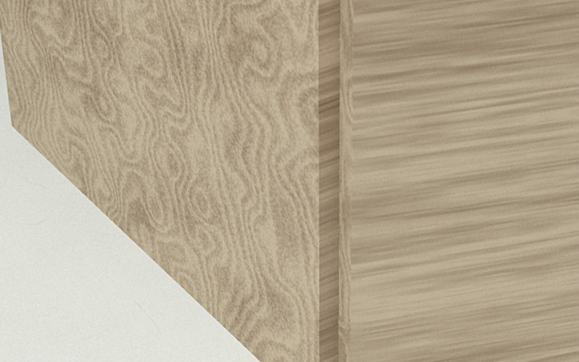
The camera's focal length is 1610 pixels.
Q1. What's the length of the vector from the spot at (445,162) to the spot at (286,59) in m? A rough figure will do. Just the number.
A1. 0.05

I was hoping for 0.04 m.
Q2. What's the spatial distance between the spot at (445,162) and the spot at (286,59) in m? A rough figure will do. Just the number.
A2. 0.05

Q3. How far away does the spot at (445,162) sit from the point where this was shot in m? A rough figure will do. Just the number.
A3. 0.46

